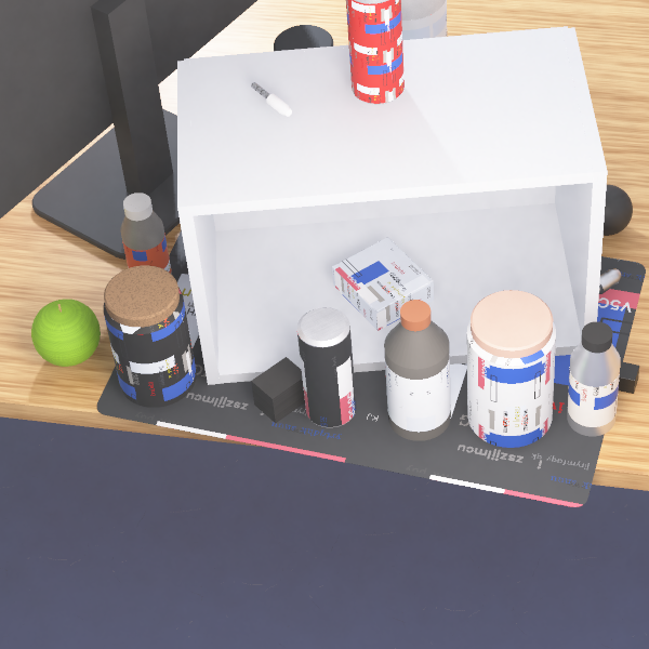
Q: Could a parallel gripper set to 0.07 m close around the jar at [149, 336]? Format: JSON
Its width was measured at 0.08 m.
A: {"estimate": false}
